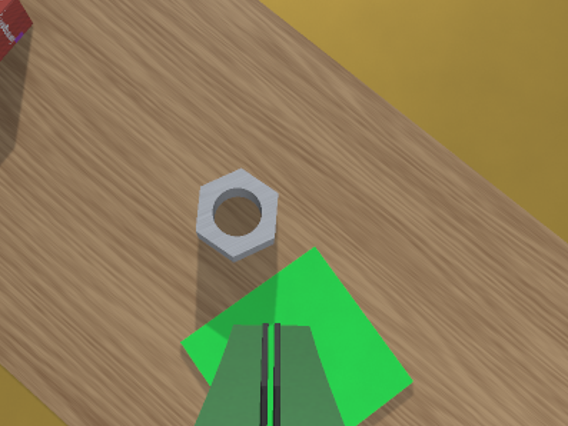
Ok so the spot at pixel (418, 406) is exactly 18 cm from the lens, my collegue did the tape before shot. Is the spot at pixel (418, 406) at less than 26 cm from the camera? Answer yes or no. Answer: Yes.
